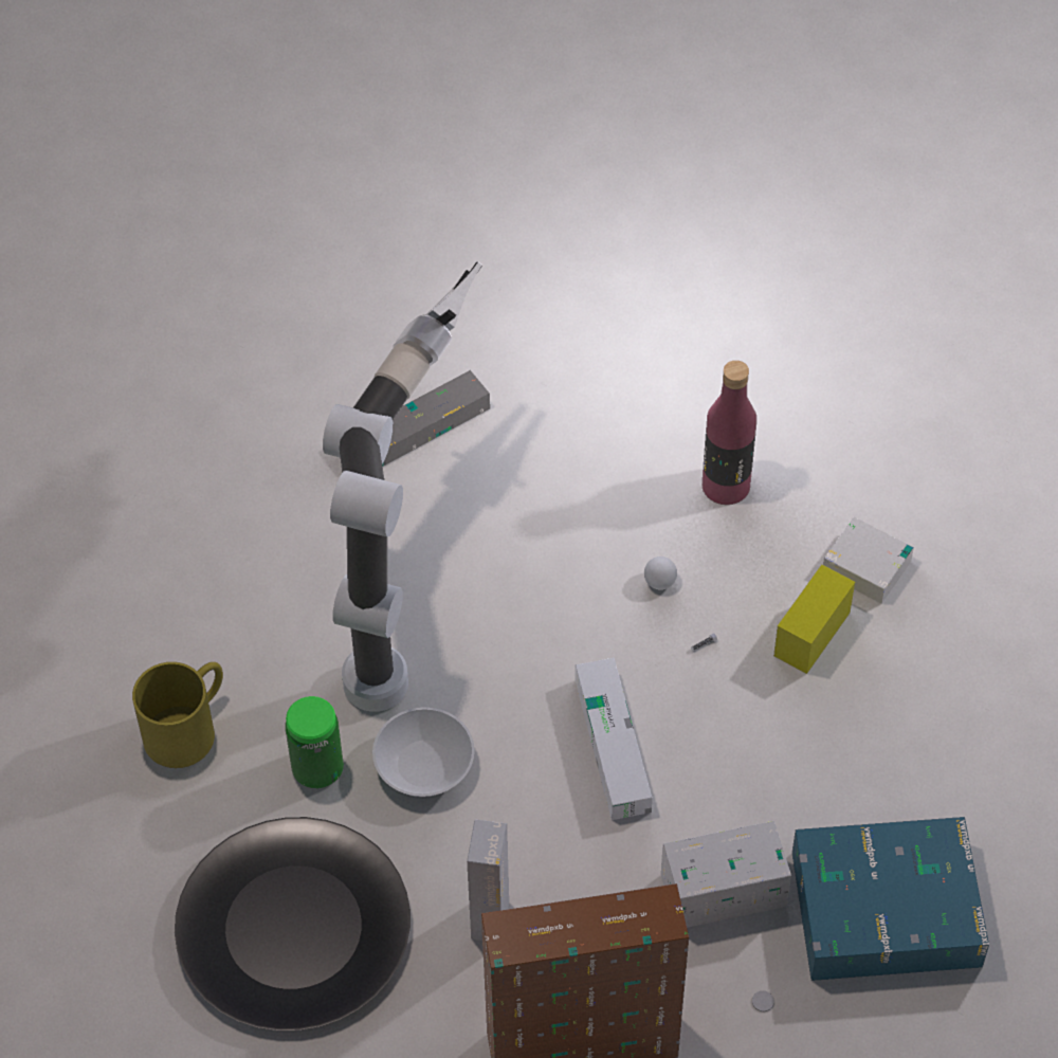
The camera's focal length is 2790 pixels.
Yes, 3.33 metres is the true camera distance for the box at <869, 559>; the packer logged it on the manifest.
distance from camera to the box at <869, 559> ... 3.33 metres
